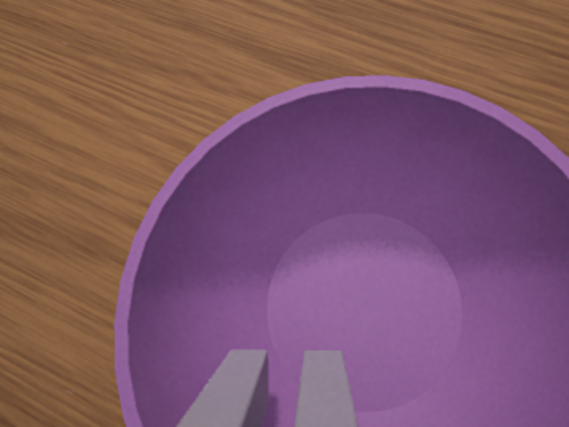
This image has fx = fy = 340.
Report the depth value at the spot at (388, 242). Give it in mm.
99
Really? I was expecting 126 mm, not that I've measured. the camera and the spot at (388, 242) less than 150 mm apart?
yep
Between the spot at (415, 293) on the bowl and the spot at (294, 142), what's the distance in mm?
55
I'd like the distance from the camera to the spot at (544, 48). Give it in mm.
109
